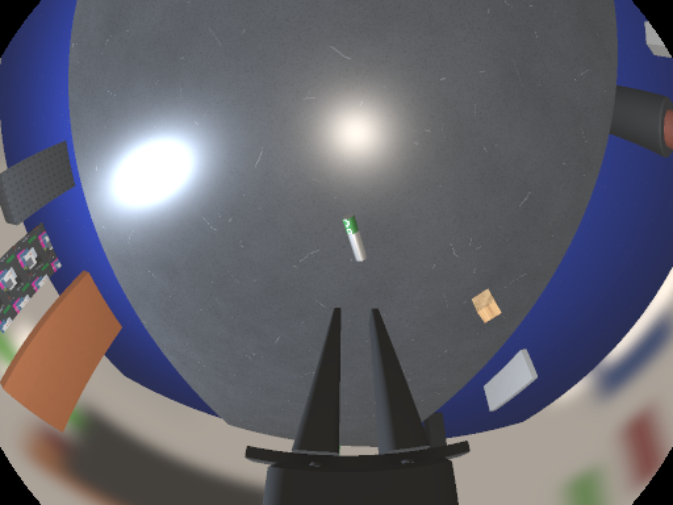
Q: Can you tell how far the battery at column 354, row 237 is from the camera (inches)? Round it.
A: around 8 inches
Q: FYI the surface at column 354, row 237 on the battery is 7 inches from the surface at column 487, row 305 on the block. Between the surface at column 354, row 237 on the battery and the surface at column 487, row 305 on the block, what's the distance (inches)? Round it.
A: 7 inches
